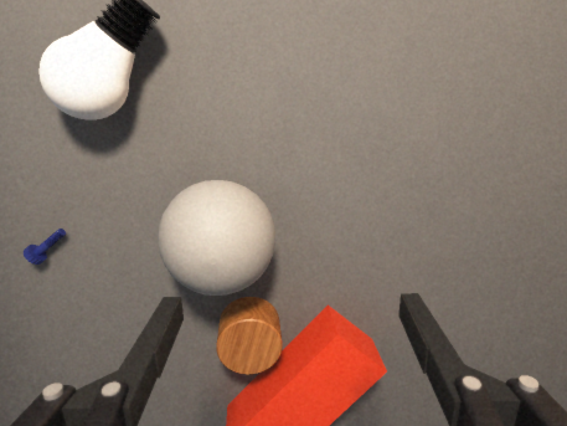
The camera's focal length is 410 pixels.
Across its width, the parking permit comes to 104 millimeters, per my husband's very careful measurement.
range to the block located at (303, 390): 305 millimeters
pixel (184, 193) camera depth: 251 millimeters
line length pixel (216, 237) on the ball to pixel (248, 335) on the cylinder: 100 millimeters
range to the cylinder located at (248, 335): 296 millimeters
